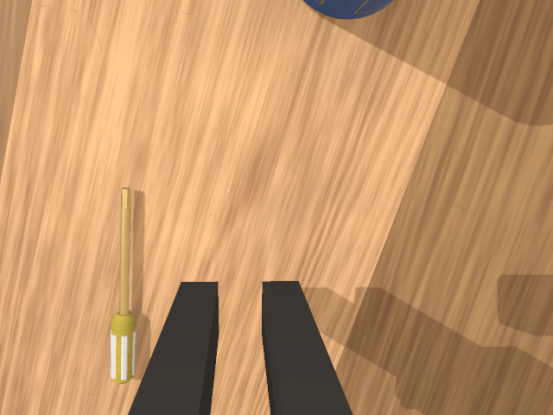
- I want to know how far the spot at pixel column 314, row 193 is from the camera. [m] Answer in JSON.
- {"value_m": 0.193}
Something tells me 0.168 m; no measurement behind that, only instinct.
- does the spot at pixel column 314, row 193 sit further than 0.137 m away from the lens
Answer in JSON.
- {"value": true}
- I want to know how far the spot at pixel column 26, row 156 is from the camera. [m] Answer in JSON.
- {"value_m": 0.169}
